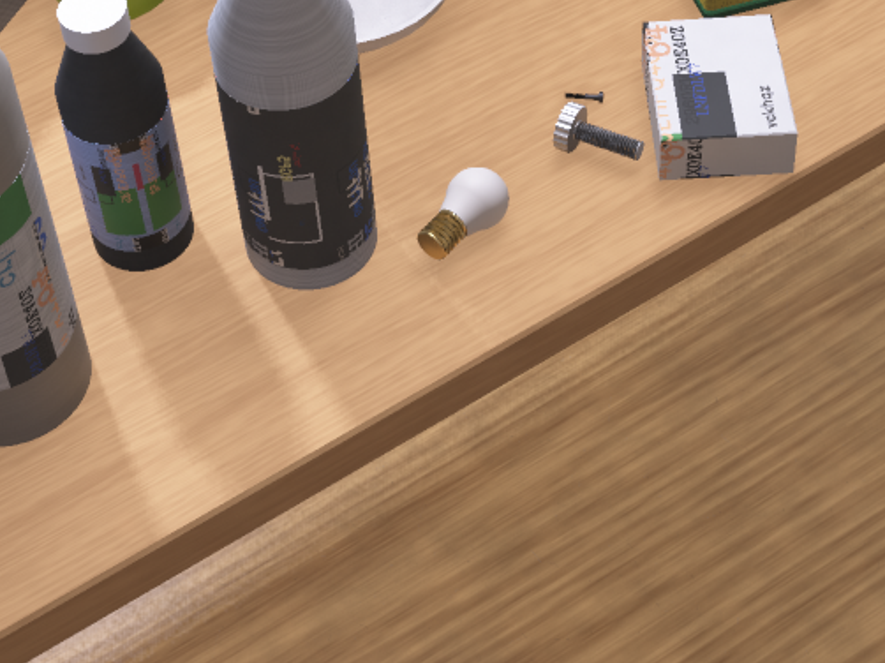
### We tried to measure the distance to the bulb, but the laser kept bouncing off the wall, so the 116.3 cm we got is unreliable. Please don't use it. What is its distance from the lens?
about 94.5 cm

